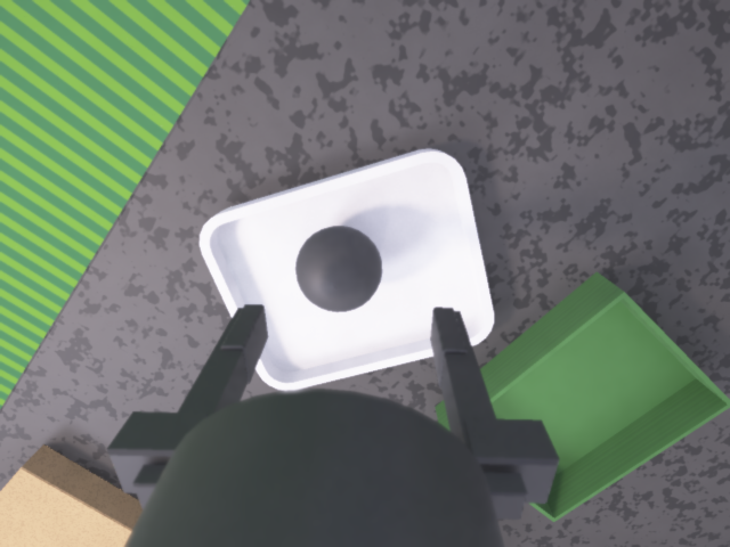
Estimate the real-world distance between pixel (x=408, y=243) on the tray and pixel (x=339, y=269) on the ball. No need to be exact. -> Approx. 5 centimeters.
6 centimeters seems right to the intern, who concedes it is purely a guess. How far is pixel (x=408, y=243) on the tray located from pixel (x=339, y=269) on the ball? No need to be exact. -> Approx. 5 centimeters.
